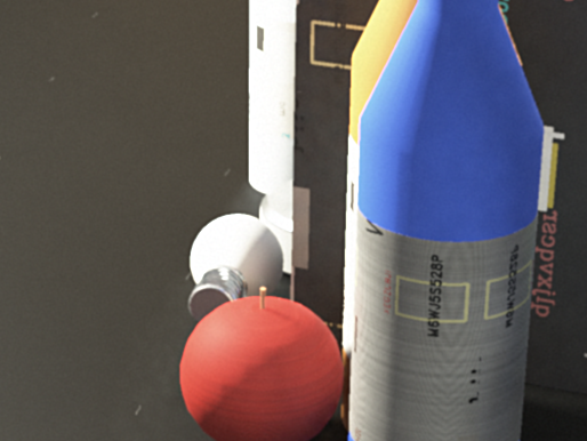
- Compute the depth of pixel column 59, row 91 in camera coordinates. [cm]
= 130.2
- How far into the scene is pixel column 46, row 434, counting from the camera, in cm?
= 87.8
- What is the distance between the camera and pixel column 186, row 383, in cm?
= 84.6
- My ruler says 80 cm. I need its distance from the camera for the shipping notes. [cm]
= 80
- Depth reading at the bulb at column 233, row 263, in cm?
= 91.2
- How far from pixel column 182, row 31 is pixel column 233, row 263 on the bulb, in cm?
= 47
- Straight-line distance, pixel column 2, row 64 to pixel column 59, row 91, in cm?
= 7
